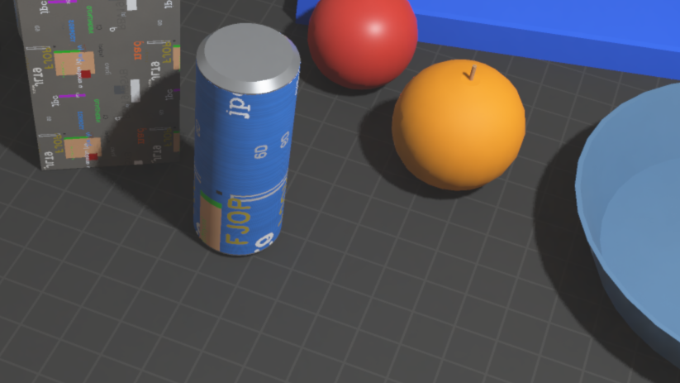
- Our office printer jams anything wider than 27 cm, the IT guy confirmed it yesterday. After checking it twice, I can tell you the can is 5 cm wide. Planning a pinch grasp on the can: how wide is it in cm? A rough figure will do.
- That's given as 5 cm.
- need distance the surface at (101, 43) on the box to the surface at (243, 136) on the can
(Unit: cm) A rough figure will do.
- It comes to 10 cm.
